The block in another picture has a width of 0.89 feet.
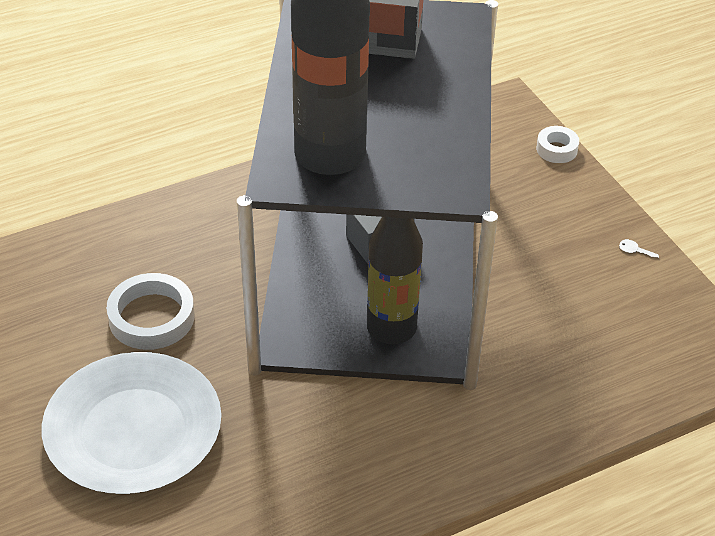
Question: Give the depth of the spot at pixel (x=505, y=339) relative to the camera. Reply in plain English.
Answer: The camera is separated from the spot at pixel (x=505, y=339) by 5.2 feet.

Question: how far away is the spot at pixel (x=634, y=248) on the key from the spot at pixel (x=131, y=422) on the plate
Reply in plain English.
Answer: Straight-line distance, the spot at pixel (x=131, y=422) on the plate to the spot at pixel (x=634, y=248) on the key: 2.2 feet.

